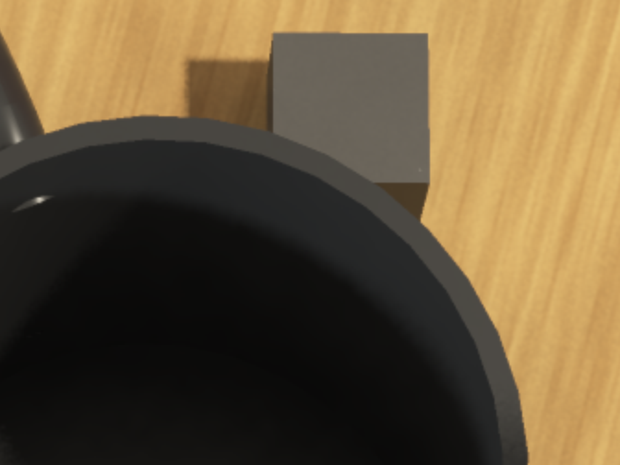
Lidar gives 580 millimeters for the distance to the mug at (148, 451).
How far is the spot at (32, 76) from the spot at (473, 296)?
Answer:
109 millimeters
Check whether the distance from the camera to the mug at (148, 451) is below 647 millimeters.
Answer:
Yes
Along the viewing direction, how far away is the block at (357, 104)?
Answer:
577 millimeters
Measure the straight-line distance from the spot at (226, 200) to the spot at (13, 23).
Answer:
82 millimeters
